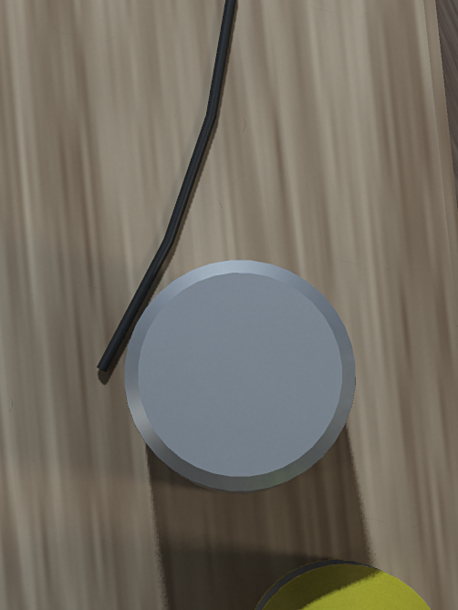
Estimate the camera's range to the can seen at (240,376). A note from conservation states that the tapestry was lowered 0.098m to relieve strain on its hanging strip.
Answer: about 0.699m
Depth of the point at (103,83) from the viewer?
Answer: about 0.83m
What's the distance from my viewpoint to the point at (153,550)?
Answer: about 0.816m
